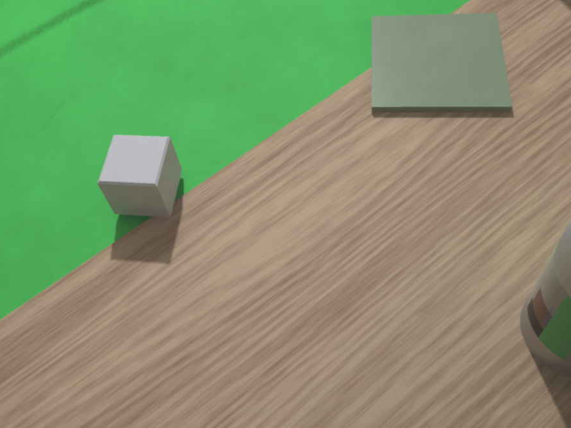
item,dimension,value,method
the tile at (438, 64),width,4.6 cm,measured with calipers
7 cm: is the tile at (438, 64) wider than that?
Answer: no
